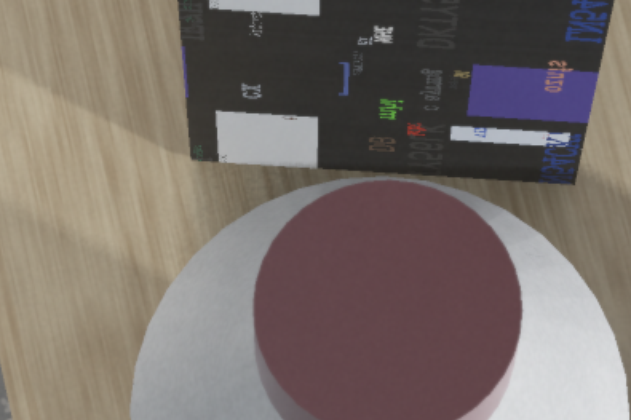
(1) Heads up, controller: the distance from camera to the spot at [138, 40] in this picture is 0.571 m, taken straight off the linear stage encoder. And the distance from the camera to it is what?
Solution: 0.571 m
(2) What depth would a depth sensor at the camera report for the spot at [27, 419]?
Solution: 0.553 m
